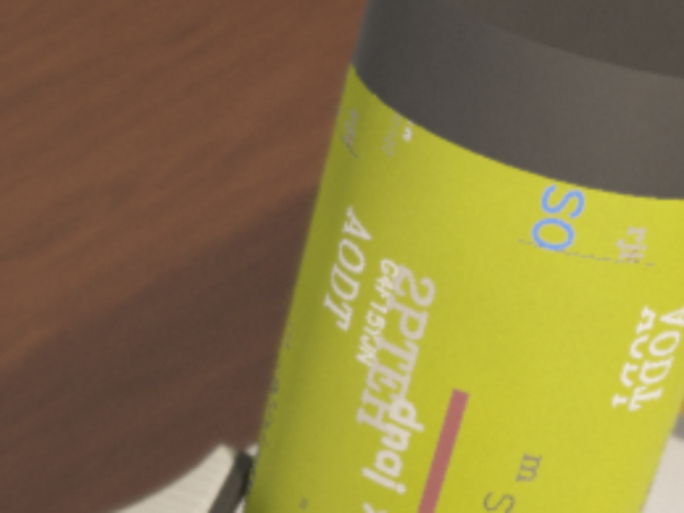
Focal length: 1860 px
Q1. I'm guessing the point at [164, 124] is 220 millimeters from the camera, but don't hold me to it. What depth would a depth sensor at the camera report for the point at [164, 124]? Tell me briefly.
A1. 1293 millimeters, roughly.

